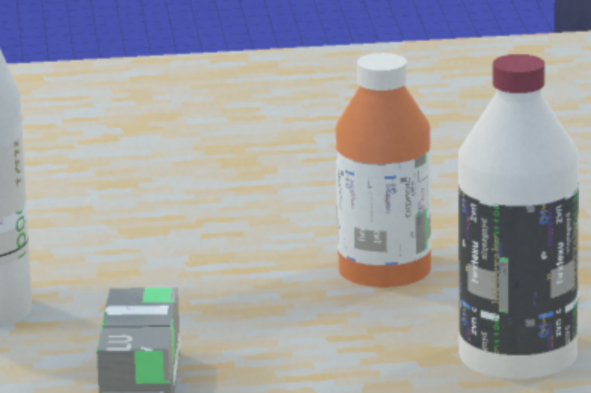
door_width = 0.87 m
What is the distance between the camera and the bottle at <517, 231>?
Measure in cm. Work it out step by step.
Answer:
Real size: about 19.1 cm
Edges: (518, 54), (518, 378)
Size in pixels = 378 - 54 = 324 px
Focal length: about 3450 px
Distance = focal length * real size / size in pixels = 3450 * 19.1 / 324 = 203.4 cm
